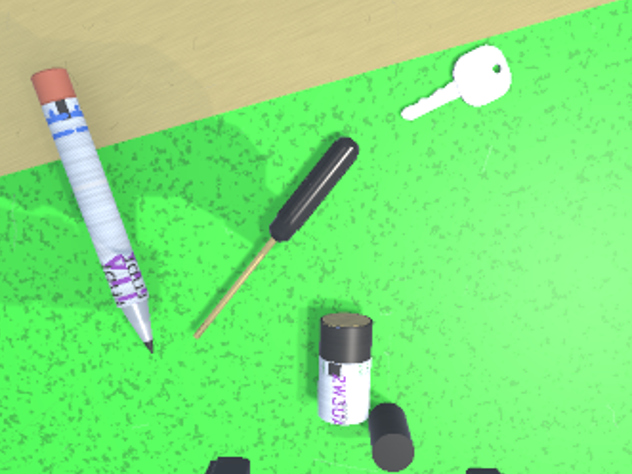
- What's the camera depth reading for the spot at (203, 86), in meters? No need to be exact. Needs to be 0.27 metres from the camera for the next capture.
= 0.31
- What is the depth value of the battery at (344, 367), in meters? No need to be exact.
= 0.3
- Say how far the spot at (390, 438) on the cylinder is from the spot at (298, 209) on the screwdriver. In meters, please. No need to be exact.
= 0.12
